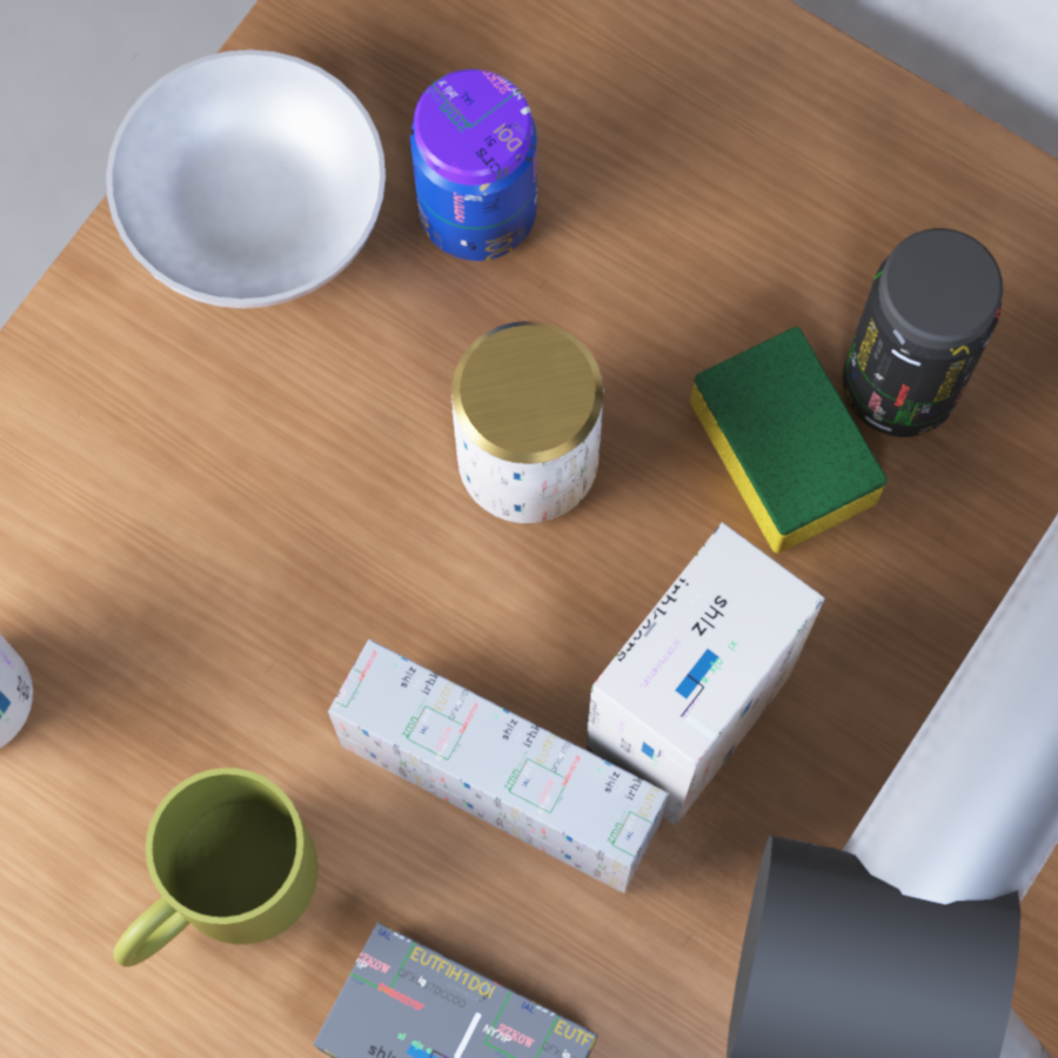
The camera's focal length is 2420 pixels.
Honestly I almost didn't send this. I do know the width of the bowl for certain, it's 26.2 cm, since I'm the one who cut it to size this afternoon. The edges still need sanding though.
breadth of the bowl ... 26.2 cm
